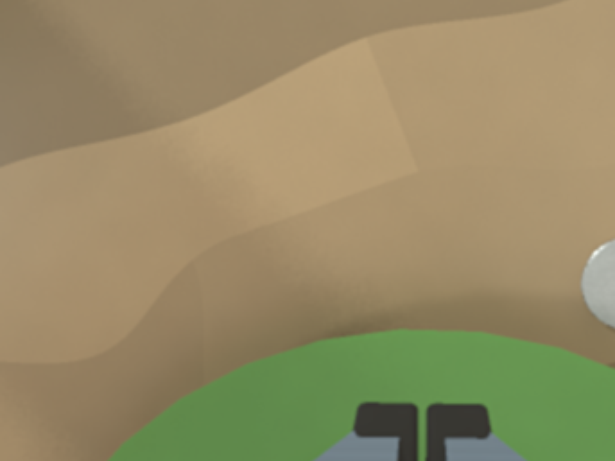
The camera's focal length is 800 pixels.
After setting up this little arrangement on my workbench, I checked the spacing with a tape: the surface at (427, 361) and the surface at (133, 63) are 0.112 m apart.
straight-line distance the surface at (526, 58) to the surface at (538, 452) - 0.107 m
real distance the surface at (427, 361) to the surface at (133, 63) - 0.112 m
